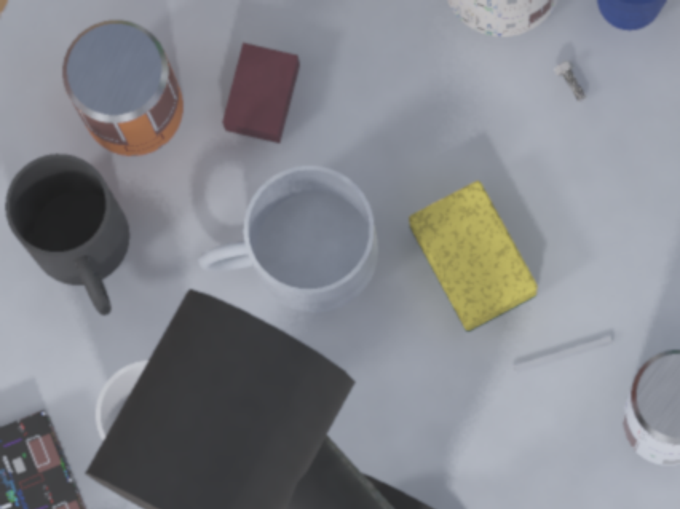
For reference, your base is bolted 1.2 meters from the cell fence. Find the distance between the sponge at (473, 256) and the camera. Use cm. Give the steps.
Physical size ≈ 9.4 cm
Endpoints: (442, 199), (504, 313)
Apparent size = √((504 - 442)² + (313 - 199)²) = 130 px
Focal length ≈ 2830 px
Depth = focal length · physical size / apparent size = 2830 · 9.4 / 130 = 204.6 cm
